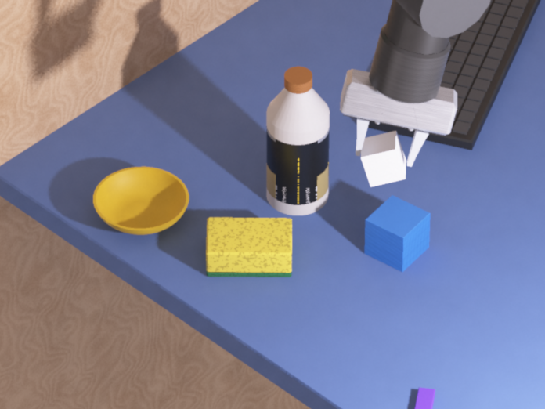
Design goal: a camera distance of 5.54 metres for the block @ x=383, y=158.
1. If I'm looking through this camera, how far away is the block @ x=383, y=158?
4.45 metres
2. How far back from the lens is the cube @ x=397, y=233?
4.68 metres
